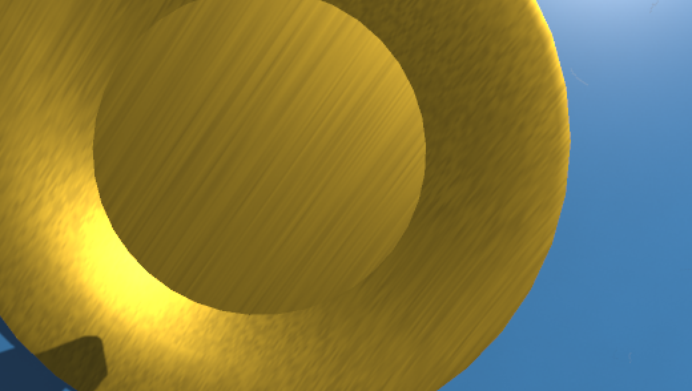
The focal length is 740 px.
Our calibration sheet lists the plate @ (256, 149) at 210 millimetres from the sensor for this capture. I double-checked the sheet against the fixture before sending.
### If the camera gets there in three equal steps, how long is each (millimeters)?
70 millimetres

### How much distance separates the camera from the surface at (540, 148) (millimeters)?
206 millimetres

